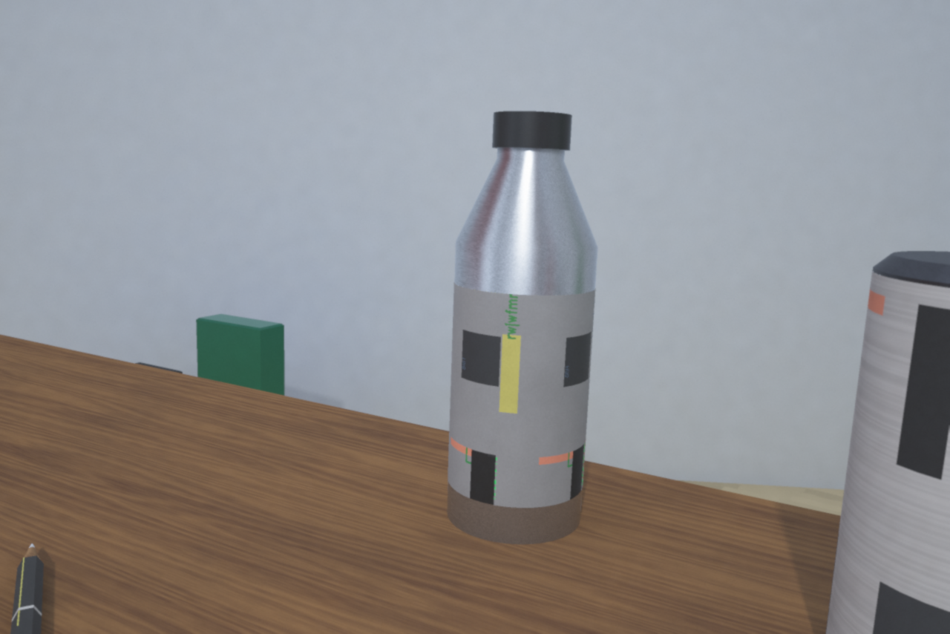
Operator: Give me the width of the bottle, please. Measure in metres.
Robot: 0.053 m
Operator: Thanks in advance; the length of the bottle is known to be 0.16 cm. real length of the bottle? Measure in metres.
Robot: That 0.16 cm doesn't fit this picture. I'd estimate 0.163 m.
